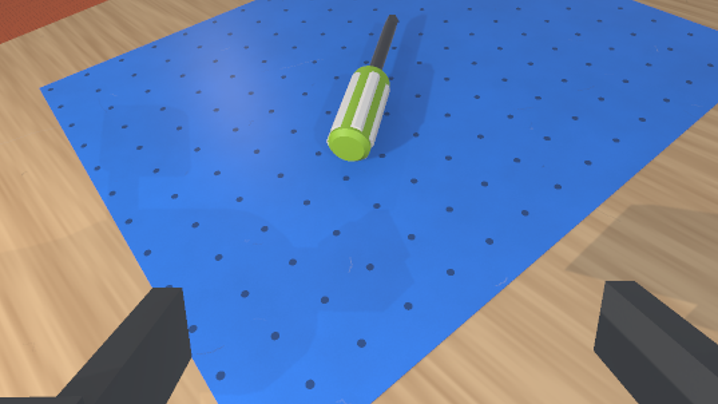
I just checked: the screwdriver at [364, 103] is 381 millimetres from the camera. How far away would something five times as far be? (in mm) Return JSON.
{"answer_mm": 1905}
